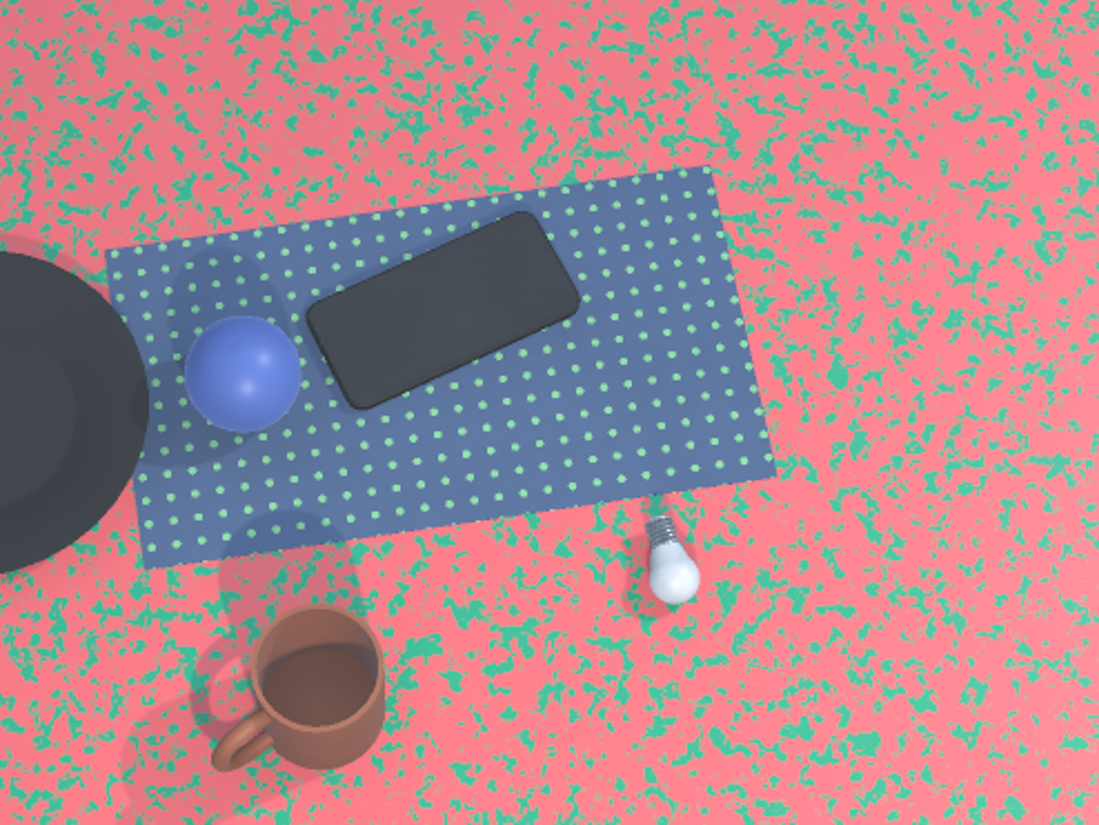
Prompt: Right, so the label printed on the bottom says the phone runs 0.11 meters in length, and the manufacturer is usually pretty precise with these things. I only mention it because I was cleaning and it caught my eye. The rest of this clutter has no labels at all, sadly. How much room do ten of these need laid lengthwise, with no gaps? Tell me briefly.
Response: That comes to 1.1 meters.

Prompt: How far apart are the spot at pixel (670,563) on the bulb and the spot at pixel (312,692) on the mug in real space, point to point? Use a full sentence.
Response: From the spot at pixel (670,563) on the bulb to the spot at pixel (312,692) on the mug it is 0.15 meters.

